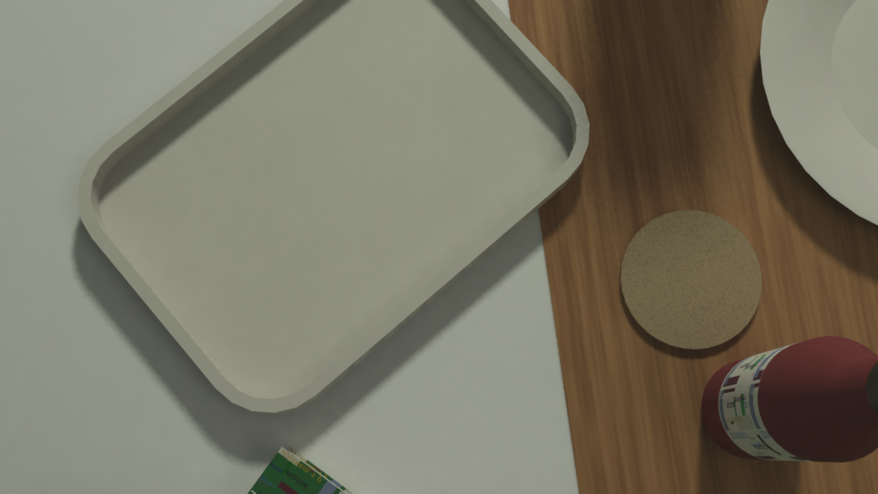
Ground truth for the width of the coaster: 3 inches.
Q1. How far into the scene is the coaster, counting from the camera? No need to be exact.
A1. 23 inches from the camera.

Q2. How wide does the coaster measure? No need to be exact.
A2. 3 inches

